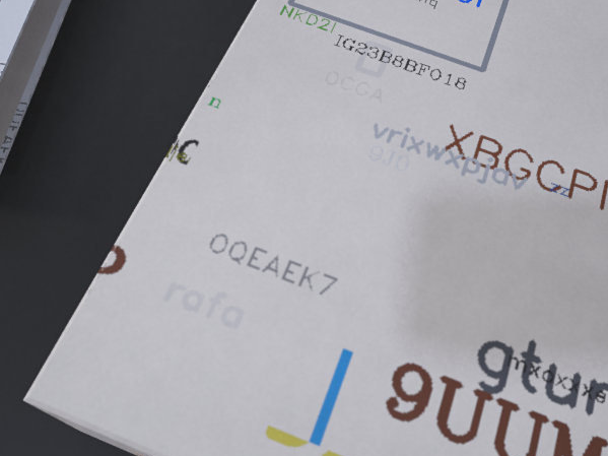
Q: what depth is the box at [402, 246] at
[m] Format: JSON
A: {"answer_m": 0.116}
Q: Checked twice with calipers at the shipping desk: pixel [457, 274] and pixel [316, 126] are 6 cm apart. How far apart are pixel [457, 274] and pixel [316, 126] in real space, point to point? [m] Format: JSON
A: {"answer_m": 0.06}
